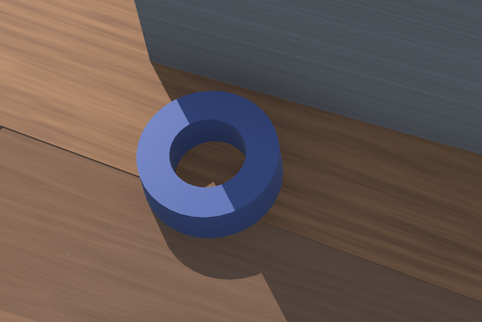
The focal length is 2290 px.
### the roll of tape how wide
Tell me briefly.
The physical width of the roll of tape comes out to 5.9 cm.

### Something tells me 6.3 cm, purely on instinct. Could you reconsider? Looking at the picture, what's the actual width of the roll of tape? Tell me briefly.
Width-wise, the roll of tape comes in at 5.9 cm.

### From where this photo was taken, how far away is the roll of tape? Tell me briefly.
The z-distance from the camera to the roll of tape is 96 cm.

